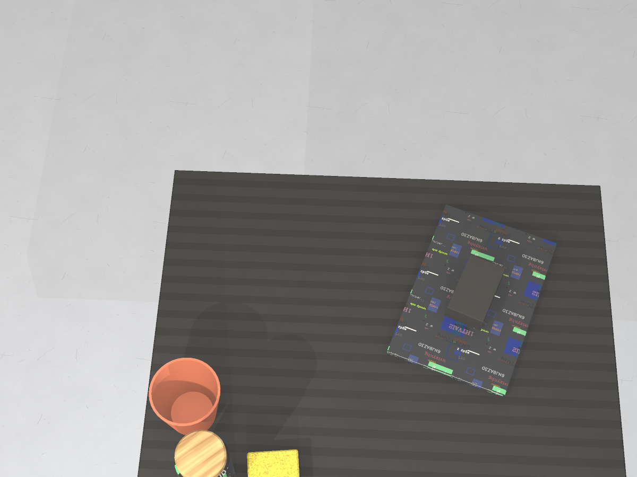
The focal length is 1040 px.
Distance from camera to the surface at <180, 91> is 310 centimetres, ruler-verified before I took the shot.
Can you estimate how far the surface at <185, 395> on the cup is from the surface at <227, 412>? Straight line: 7.6 centimetres.
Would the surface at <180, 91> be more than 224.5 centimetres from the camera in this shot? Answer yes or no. yes
